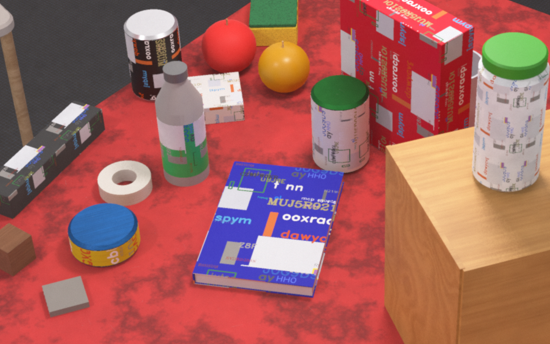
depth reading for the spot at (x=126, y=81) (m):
3.53
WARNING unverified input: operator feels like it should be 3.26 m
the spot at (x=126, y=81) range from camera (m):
3.53
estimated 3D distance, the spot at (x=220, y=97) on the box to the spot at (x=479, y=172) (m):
0.57
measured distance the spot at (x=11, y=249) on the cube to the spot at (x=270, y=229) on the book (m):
0.31
